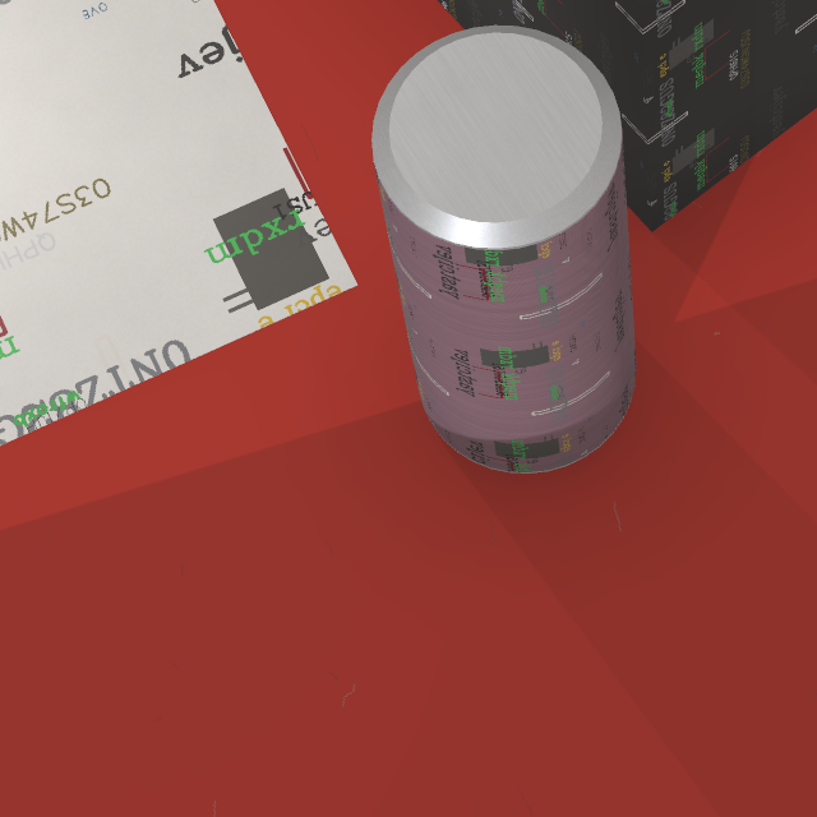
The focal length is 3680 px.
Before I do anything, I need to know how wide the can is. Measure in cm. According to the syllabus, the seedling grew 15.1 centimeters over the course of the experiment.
5.2
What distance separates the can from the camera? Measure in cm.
76.8
